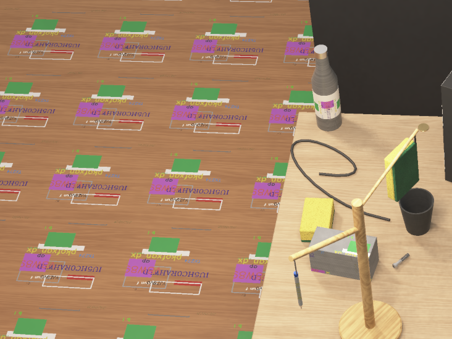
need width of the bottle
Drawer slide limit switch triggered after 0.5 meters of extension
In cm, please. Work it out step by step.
Depth: about 324.3 cm
Opposite edges: (312, 89), (338, 86)
Span in pixels = sqrt((338 - 312)^2 + (89 - 86)^2) = 26 px
Focal length: about 1430 px
True span = depth * span in pixels / focal length = 324.3 * 26 / 1430 = 5.9 cm
